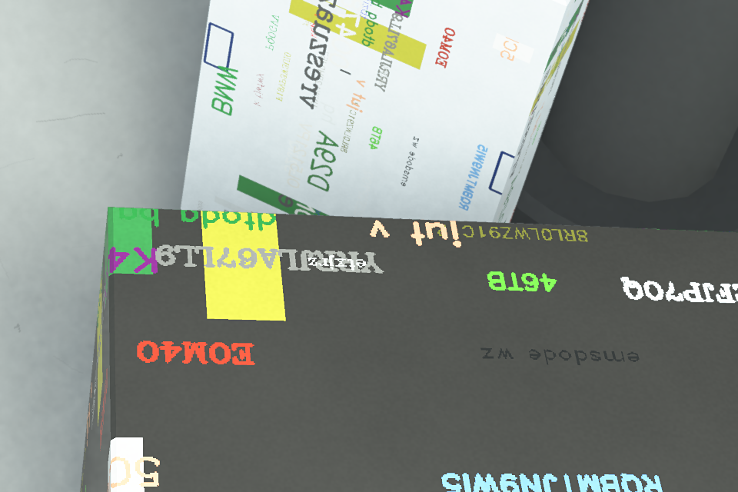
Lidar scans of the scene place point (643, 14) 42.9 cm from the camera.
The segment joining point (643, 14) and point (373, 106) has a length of 9.1 cm.
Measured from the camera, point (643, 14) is 42.9 cm away.
